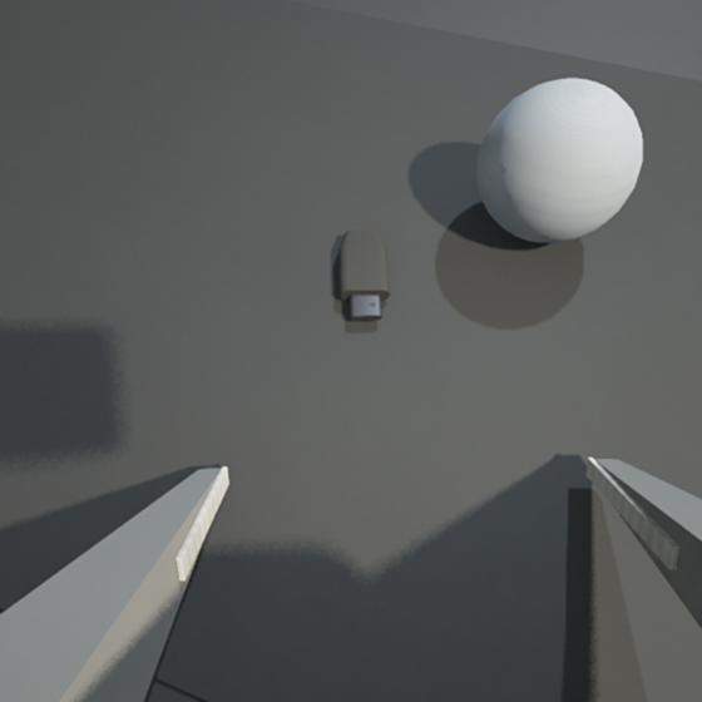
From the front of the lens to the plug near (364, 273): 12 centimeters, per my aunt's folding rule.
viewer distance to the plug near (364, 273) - 12 centimeters
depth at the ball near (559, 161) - 10.4 centimeters
